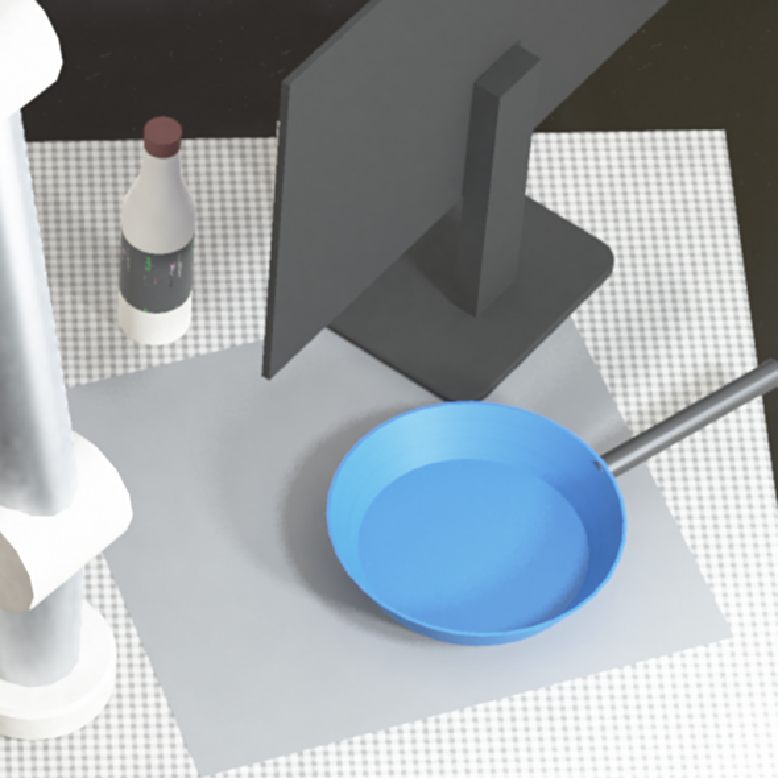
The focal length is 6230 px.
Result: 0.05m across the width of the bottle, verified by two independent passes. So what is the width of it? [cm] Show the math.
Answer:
Real size = 5.0 cm (as stated)
There's nothing to calculate: the width is 5.0 cm.
